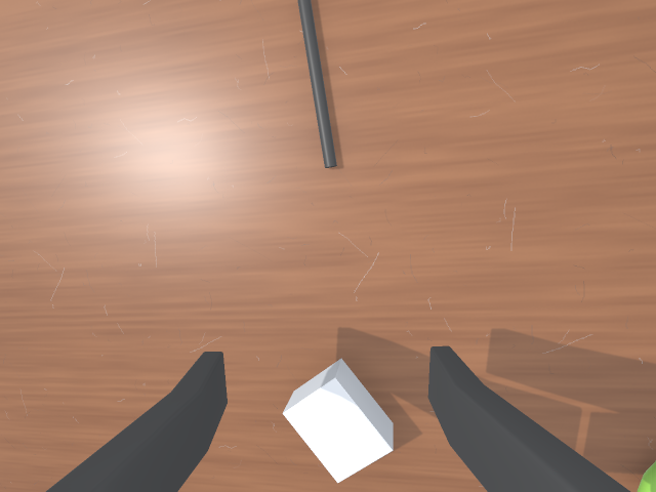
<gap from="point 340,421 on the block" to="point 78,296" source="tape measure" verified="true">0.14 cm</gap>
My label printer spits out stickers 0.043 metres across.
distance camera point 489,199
That's 0.137 metres.
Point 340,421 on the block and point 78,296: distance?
About 0.139 metres, going by the photo. Is 0.14 cm a typo?
